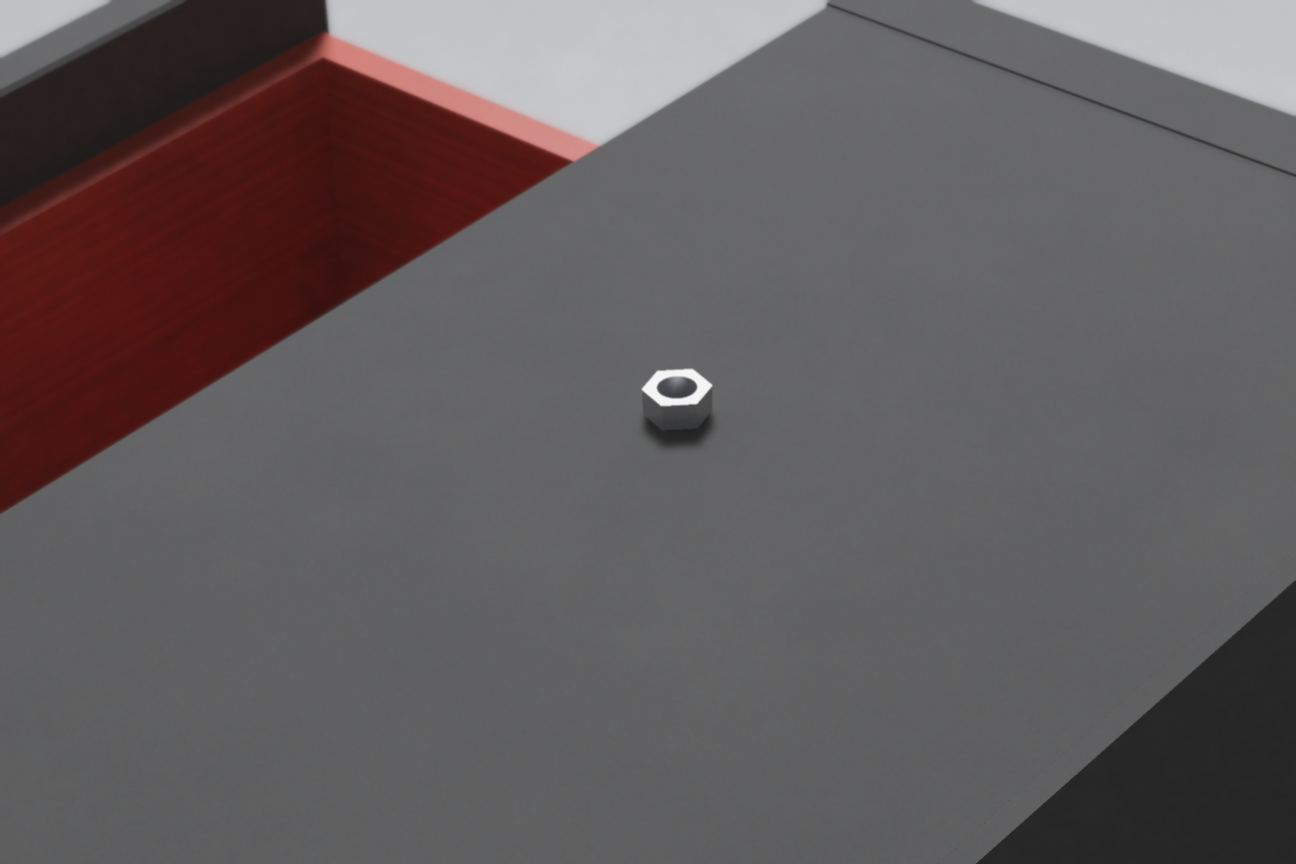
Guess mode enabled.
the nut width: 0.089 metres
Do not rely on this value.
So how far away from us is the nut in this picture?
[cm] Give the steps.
True span ≈ 1.1 cm
Edge pixels: (643, 402), (711, 398)
Span in the image = sqrt((711 - 643)^2 + (402 - 398)^2) = 68 px
Focal length ≈ 3610 px
Distance from the camera = focal length * true span / span in the image = 3610 * 1.1 / 68 = 58.4 cm
